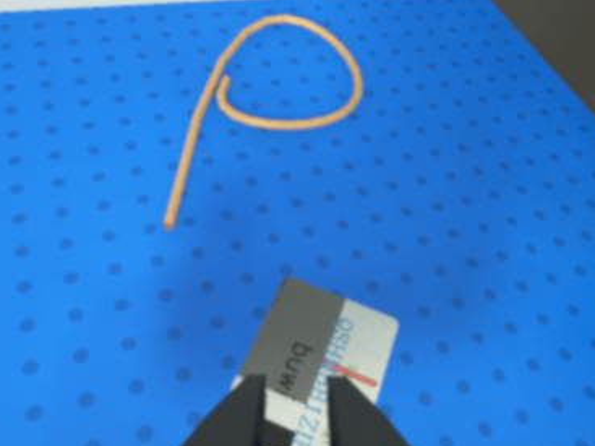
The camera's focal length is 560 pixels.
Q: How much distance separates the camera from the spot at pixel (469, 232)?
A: 283 mm
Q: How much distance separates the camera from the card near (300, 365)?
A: 225 mm
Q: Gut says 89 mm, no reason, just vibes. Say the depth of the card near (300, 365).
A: 225 mm
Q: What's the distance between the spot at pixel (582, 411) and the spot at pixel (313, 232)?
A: 137 mm
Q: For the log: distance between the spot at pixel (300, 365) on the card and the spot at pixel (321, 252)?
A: 58 mm
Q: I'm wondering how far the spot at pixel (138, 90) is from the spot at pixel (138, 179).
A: 66 mm
